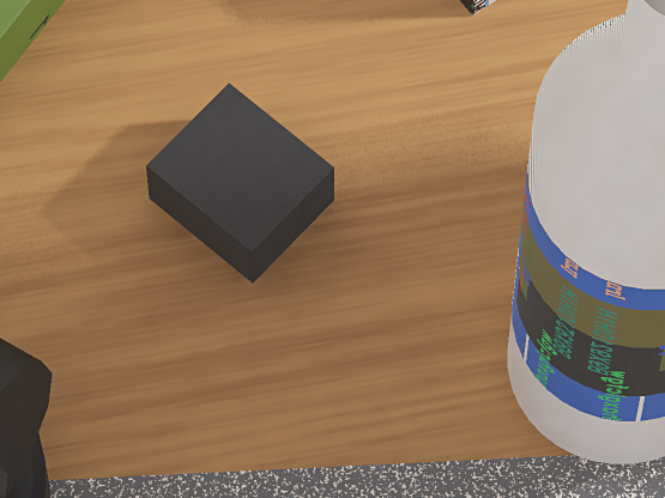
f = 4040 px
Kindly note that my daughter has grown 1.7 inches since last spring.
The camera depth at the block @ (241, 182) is 54 inches.
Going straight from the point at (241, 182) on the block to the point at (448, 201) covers 3 inches.
